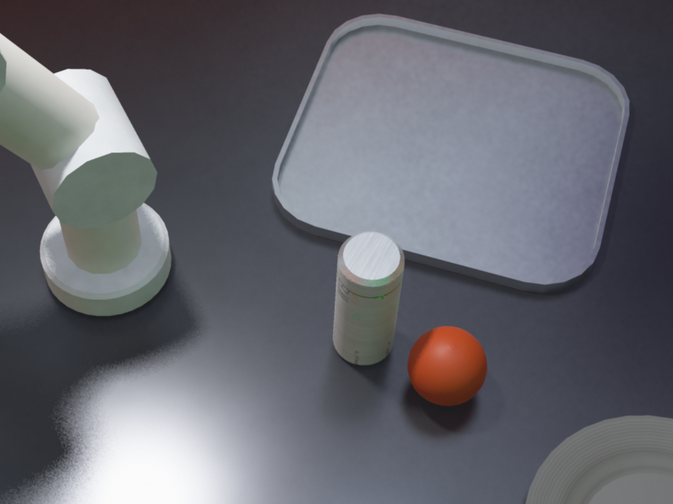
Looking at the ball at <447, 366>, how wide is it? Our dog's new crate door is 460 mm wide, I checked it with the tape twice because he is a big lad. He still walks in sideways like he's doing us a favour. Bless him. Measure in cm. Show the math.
Depth: about 102.0 cm
Edges: (419, 338), (475, 394)
Apparent size = sqrt((475 - 419)^2 + (394 - 338)^2) = 79 px
Focal length: about 1240 px
Physical size = depth * apparent size / focal length = 102.0 * 79 / 1240 = 6.5 cm
